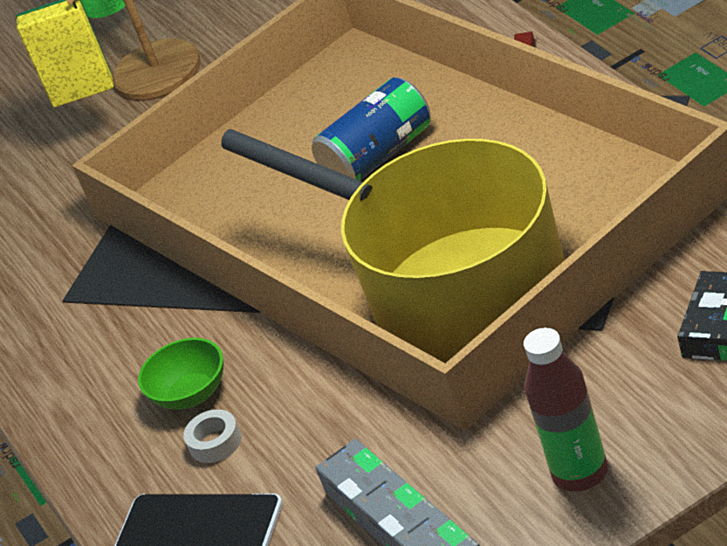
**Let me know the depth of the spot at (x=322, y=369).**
roughly 200 centimeters

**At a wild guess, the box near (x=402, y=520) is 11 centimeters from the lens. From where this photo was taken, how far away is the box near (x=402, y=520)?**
roughly 177 centimeters

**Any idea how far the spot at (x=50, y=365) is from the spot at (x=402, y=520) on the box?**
roughly 51 centimeters

